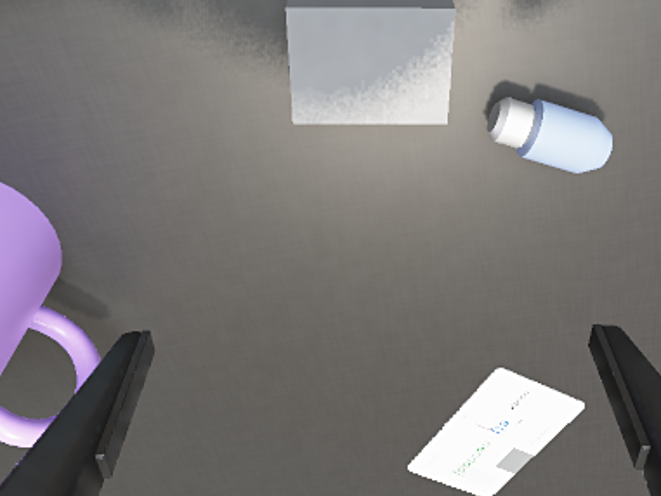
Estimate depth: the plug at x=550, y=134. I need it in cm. 24.1 cm
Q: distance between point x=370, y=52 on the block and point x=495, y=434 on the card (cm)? 22.2 cm
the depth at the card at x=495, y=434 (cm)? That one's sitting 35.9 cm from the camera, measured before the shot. 35.9 cm
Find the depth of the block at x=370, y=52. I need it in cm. 22 cm
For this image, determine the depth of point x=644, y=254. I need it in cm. 29.3 cm
